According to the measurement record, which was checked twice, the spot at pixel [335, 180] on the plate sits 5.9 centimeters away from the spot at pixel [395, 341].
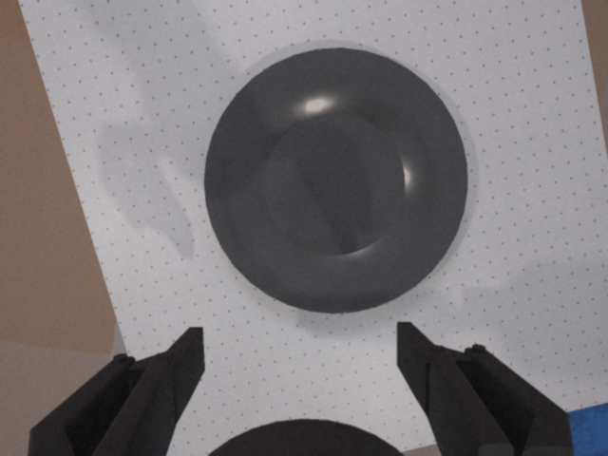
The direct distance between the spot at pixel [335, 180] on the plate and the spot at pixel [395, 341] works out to 5.9 centimeters.
